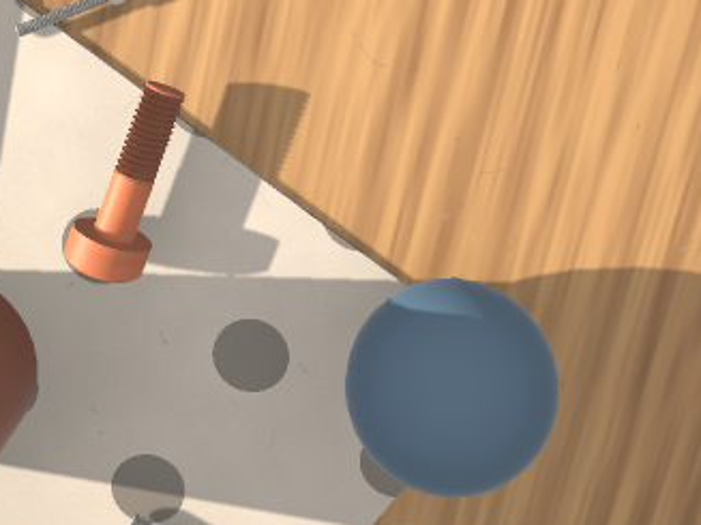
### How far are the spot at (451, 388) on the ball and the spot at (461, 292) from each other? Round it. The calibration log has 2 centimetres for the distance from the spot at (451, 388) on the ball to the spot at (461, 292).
2 centimetres

